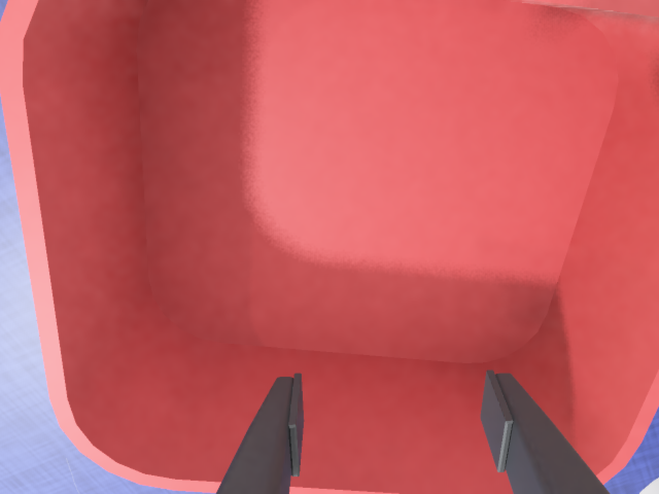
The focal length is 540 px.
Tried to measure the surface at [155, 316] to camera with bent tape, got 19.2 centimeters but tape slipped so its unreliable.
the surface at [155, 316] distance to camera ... 22 centimeters
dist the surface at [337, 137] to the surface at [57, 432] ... 19.3 centimeters
